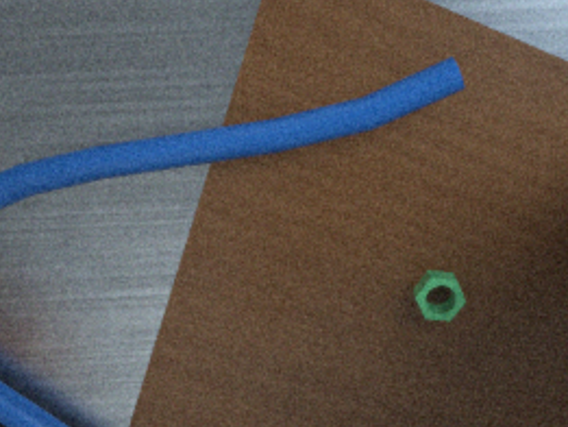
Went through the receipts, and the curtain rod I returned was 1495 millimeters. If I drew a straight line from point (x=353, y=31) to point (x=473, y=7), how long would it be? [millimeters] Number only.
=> 24
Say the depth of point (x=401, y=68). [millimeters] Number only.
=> 109
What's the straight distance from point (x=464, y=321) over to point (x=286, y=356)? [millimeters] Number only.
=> 42
